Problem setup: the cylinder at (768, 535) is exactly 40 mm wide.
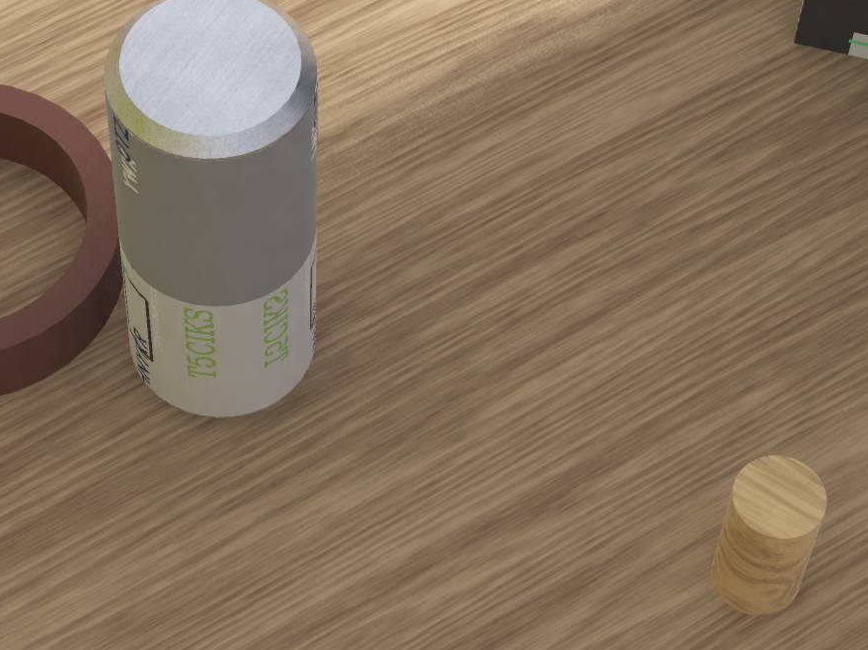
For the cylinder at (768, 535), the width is 40 mm.
